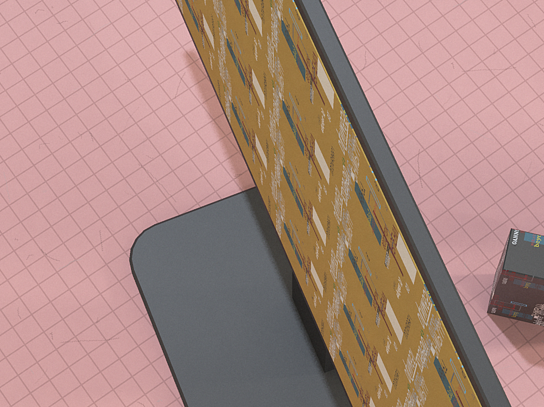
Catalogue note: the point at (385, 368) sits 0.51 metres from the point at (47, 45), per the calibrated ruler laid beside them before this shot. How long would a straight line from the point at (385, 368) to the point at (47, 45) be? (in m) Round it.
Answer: 0.51
